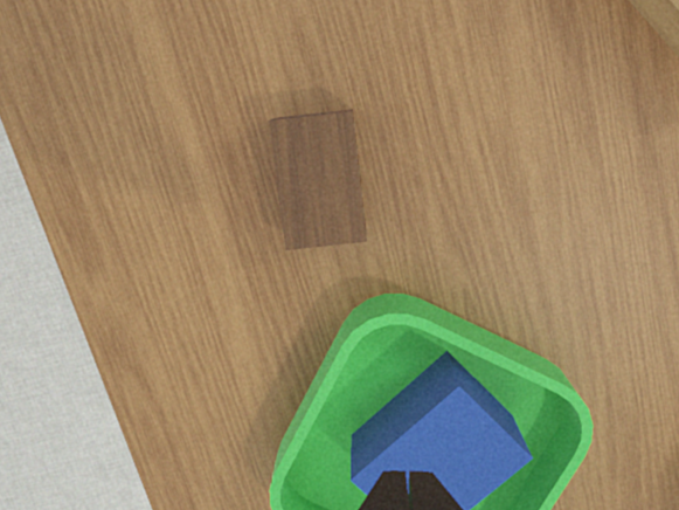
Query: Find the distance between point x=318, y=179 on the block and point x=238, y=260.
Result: 0.056 meters
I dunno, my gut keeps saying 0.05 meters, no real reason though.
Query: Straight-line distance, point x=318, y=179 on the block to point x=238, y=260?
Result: 0.056 meters
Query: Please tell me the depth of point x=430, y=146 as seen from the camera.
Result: 0.268 meters
